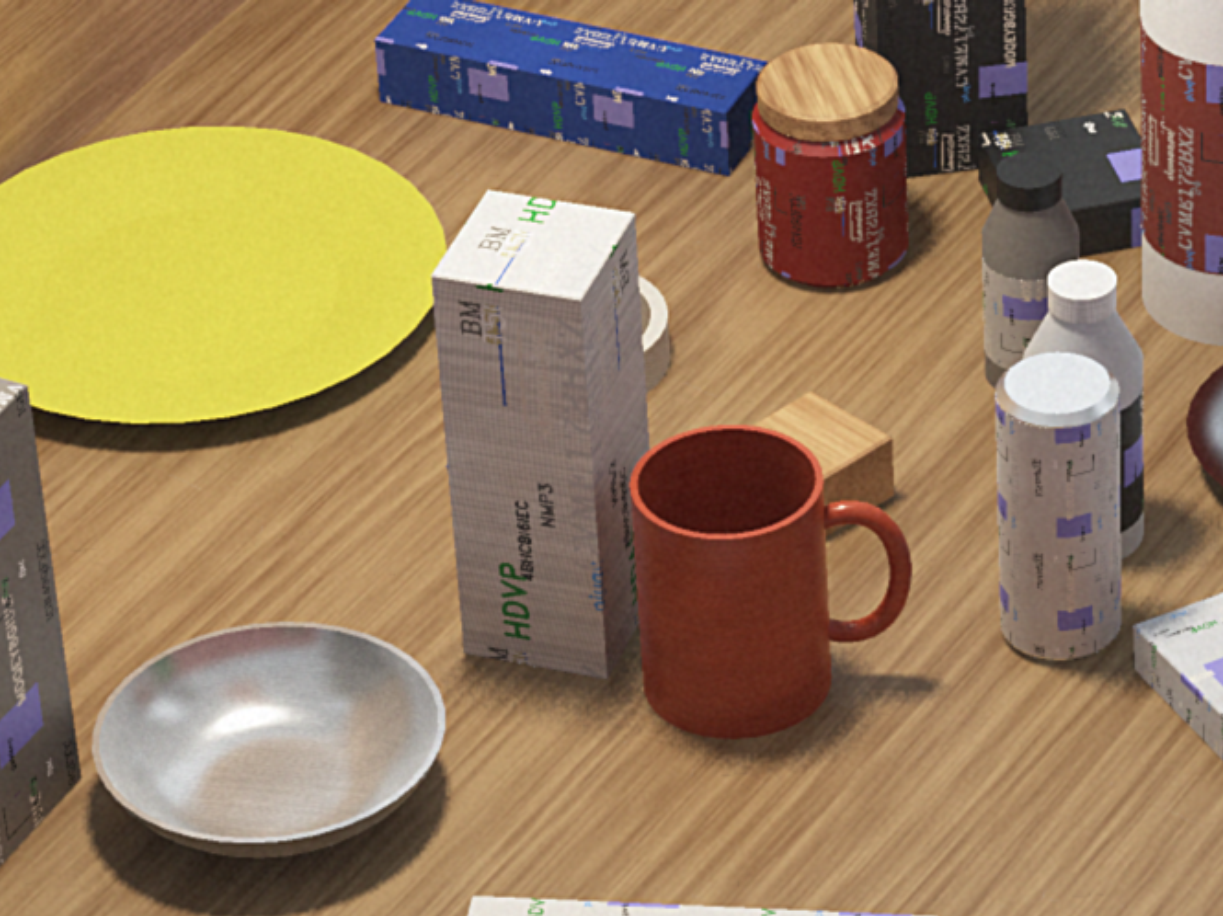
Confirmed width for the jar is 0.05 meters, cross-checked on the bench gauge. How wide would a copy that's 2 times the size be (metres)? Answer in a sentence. That would be 0.1 meters.
